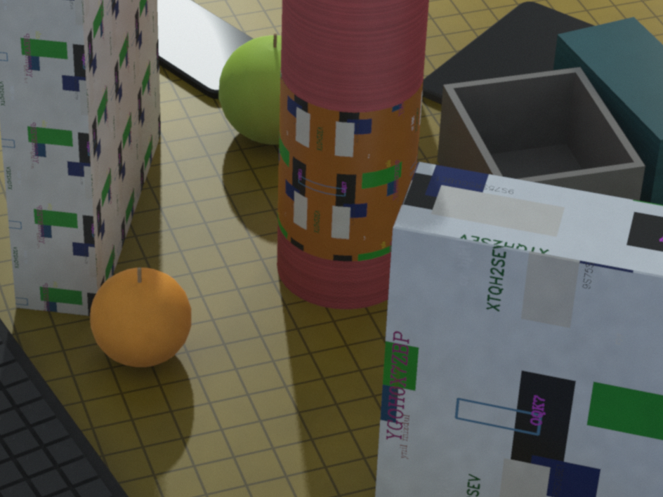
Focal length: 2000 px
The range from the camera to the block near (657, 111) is 136 cm.
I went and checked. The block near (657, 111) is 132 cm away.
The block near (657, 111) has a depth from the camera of 132 cm.
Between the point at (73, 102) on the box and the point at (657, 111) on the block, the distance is 40 cm.
